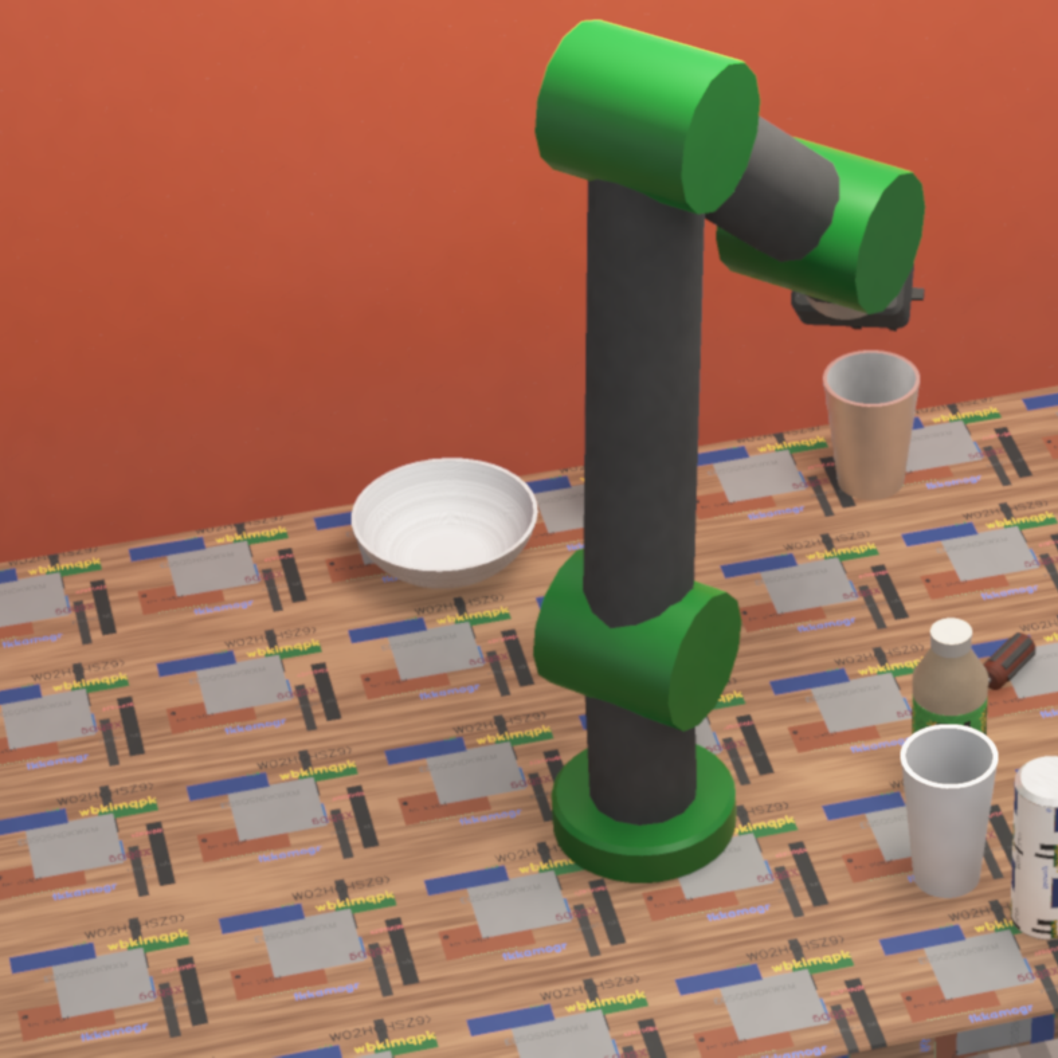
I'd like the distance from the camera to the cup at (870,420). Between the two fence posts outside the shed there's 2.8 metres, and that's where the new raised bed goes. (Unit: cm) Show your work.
Real size ≈ 12.0 cm
Endpoints: (871, 351), (871, 498)
Size in pixels = 498 - 351 = 147 px
Focal length ≈ 4210 px
Depth = focal length × real size / size in pixels = 4210 × 12.0 / 147 = 343.7 cm
